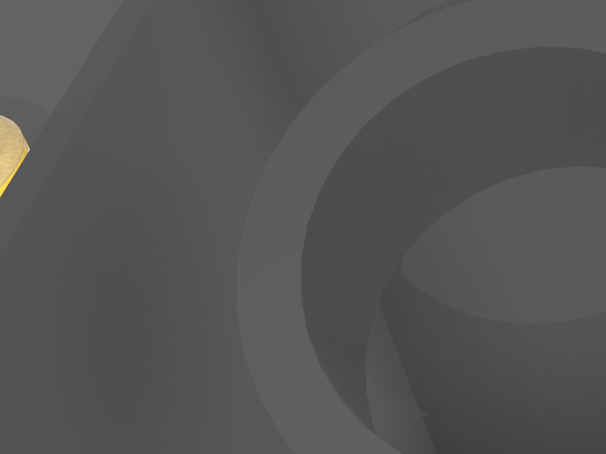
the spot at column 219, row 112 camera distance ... 42 centimetres
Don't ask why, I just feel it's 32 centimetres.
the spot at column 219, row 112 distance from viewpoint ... 42 centimetres
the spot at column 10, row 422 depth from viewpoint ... 33 centimetres
